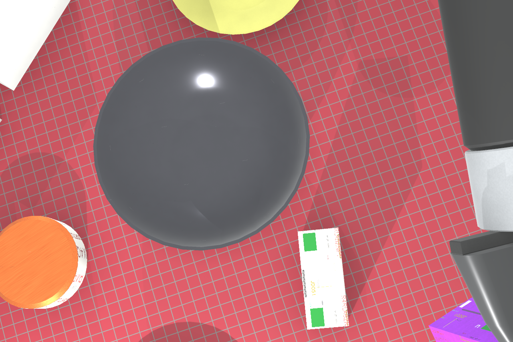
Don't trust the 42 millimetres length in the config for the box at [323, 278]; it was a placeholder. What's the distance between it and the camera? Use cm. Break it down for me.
Real size ≈ 8.0 cm
Opposite edges: (318, 229), (328, 327)
Apparent size = sqrt((328 - 318)^2 + (327 - 229)^2) = 99 px
Focal length ≈ 710 px
Distance = focal length * real size / apparent size = 710 * 8.0 / 99 = 57.4 cm
